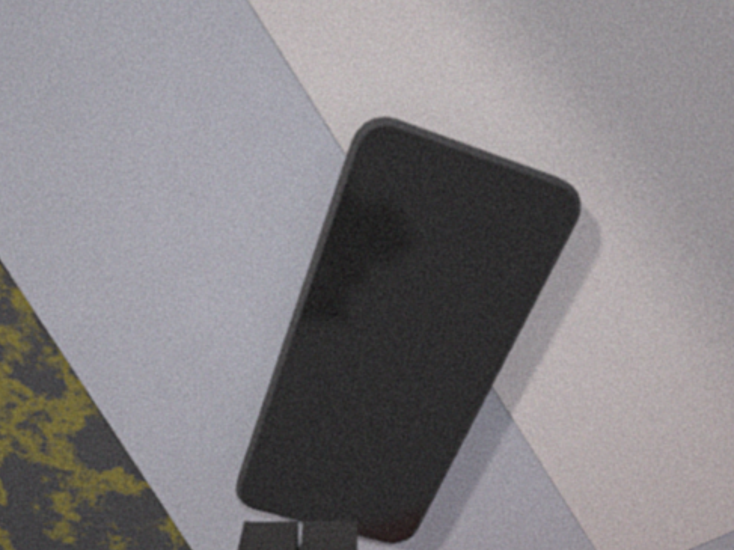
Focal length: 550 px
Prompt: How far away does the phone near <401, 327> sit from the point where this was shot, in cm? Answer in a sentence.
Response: The phone near <401, 327> has a depth from the camera of 17.1 centimetres.

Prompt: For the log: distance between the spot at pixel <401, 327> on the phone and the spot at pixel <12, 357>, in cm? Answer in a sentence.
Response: Going straight from the spot at pixel <401, 327> on the phone to the spot at pixel <12, 357> covers 89.9 centimetres.

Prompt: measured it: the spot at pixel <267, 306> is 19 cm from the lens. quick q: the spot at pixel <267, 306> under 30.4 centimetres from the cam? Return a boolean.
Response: true

